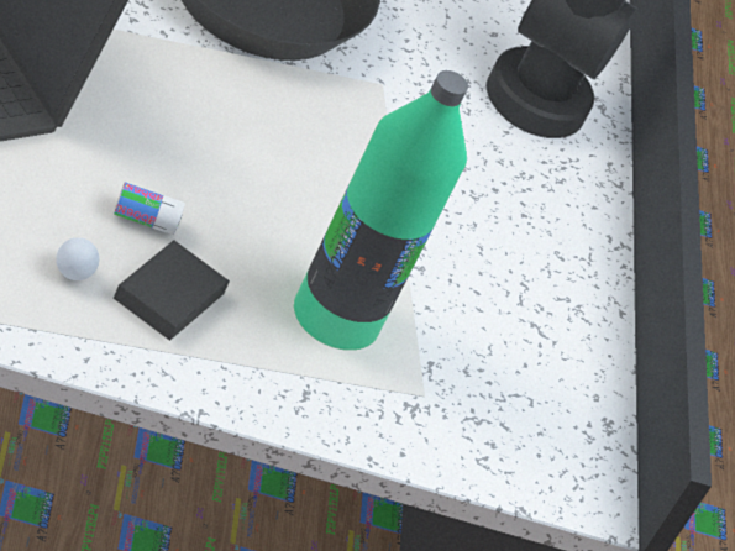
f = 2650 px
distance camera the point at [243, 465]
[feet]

Roughly 11 ft from the viewpoint.

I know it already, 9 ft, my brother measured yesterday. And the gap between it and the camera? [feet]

9 ft.

